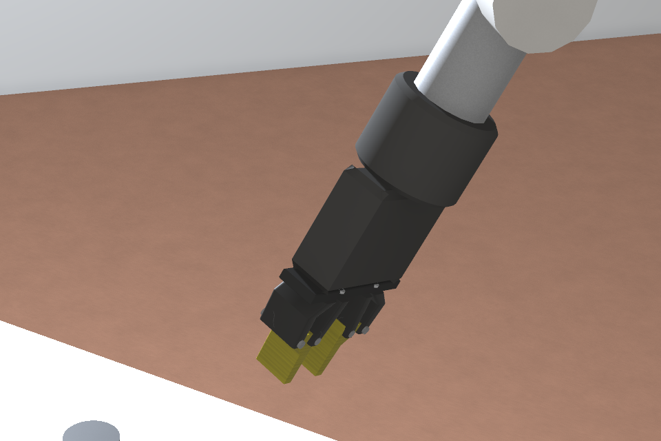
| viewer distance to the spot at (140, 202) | 142 inches |
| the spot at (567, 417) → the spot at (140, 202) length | 45 inches |
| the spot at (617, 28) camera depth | 180 inches |
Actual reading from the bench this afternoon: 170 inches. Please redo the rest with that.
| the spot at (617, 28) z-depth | 170 inches |
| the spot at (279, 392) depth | 111 inches |
